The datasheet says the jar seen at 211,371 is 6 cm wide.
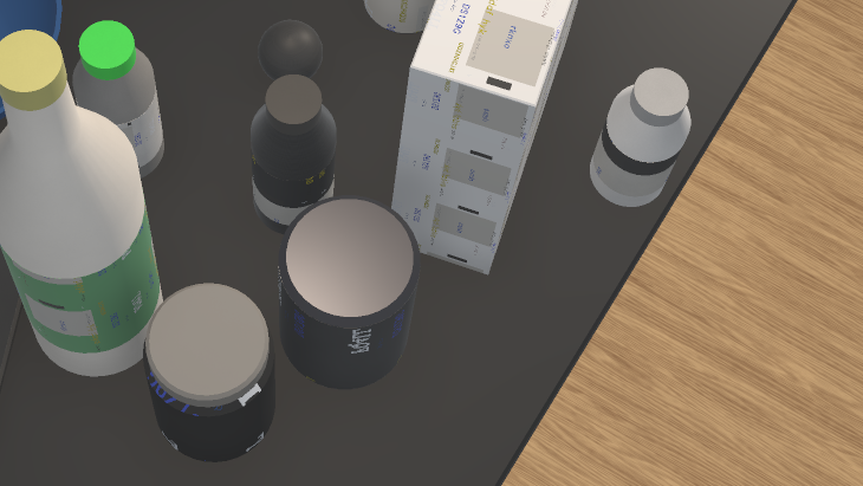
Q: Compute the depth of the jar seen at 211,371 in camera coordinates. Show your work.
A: True size ≈ 6.0 cm (as stated)
Edge pixels: (146, 372), (274, 372)
Size in the image = 274 - 146 = 128 px
Focal length ≈ 1680 px
Depth = focal length × true size / size in the image = 1680 × 6.0 / 128 = 78.8 cm
